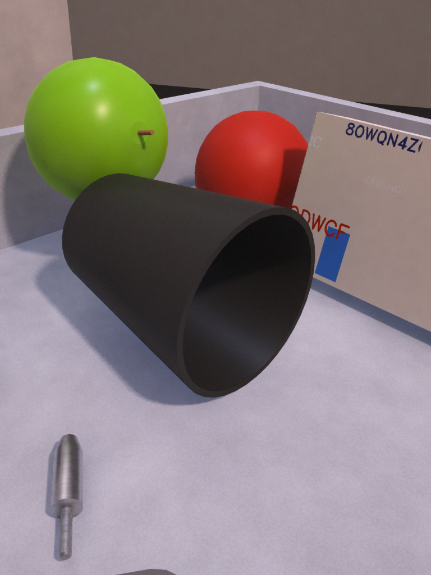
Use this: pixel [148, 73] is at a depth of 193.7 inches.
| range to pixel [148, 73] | 193.7 inches |
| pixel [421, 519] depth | 10.5 inches |
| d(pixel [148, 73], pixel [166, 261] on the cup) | 198.6 inches |
